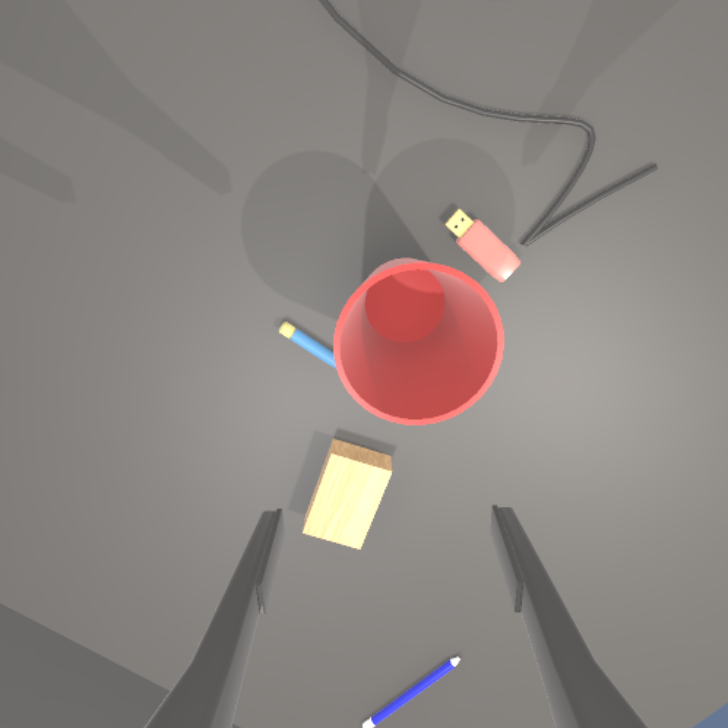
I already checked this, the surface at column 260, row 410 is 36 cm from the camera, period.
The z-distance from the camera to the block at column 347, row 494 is 36 cm.
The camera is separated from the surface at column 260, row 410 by 36 cm.
